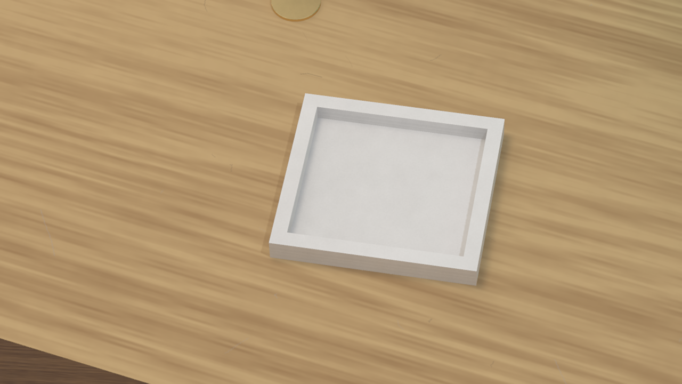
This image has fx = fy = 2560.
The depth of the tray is 114 cm.
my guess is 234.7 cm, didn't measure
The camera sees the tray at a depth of 114 cm.
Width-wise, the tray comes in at 9.2 cm.
